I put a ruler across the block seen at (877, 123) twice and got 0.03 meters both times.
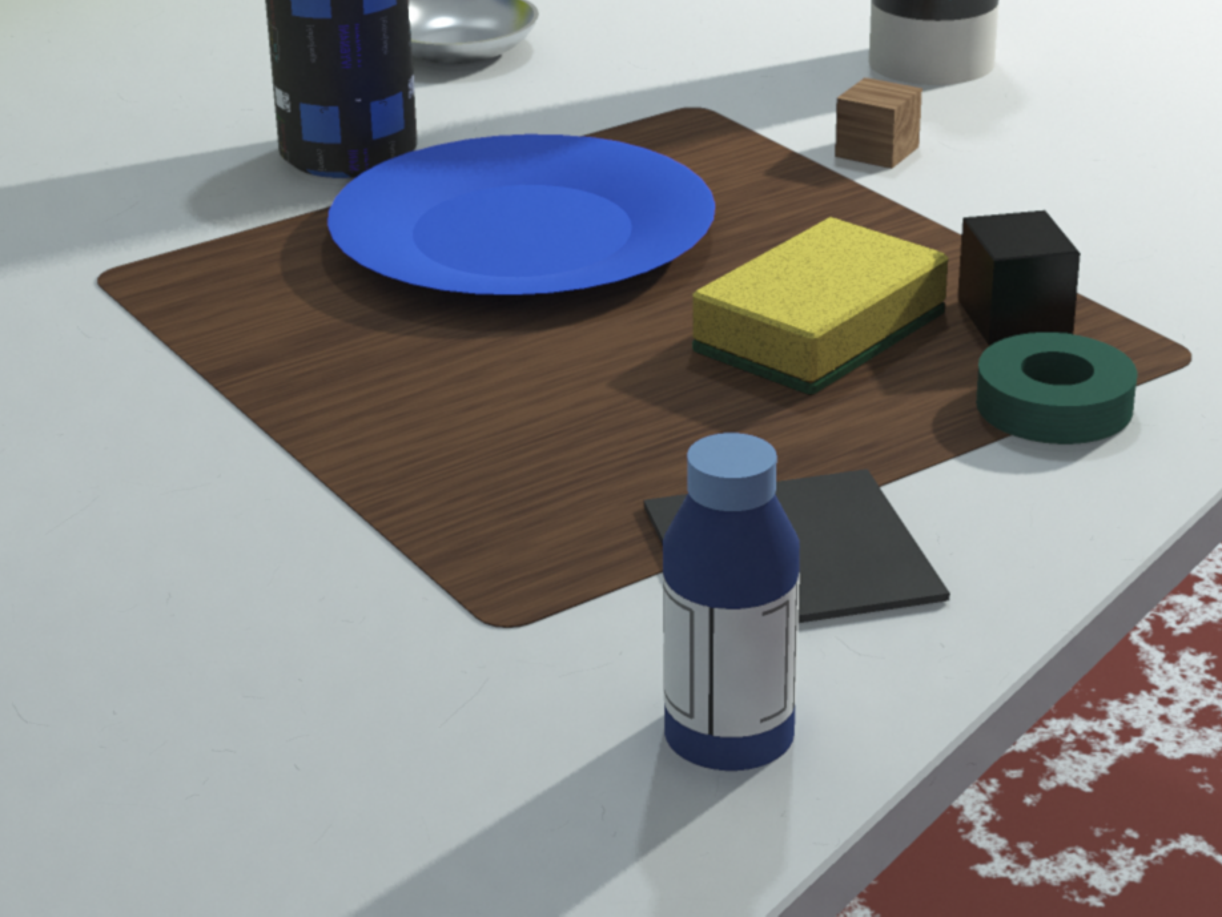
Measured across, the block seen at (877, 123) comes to 0.03 meters.
